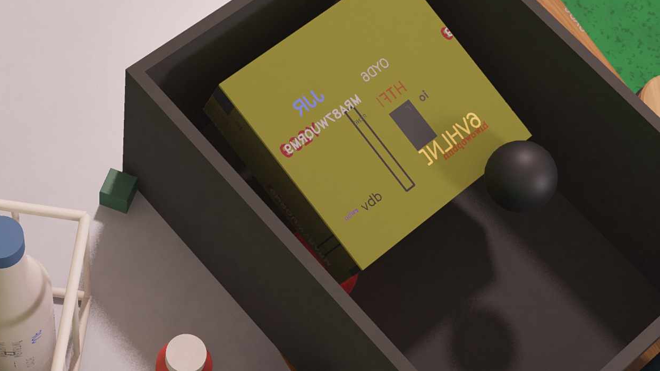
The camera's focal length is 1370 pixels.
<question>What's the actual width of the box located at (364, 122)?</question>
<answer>19.5 cm</answer>
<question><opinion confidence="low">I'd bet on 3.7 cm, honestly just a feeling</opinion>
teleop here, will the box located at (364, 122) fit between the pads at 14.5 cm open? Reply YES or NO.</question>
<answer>NO</answer>
